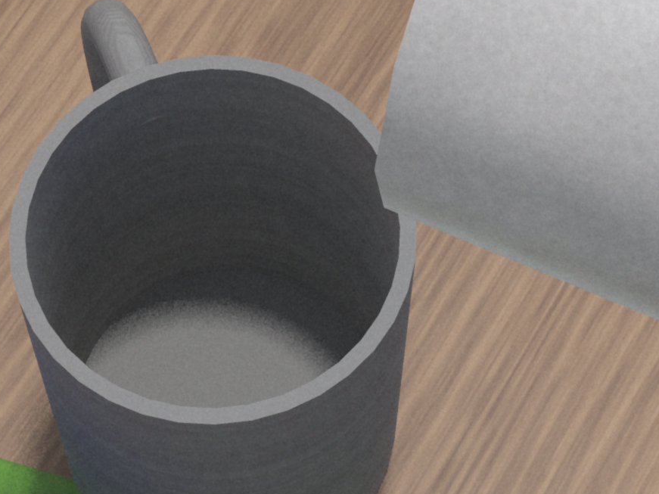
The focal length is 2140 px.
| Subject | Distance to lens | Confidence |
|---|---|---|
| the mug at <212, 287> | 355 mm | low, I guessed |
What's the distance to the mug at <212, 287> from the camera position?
About 482 mm.
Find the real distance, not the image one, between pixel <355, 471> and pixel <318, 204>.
Close to 55 mm.
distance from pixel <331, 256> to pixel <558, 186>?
Estimated: 246 mm.
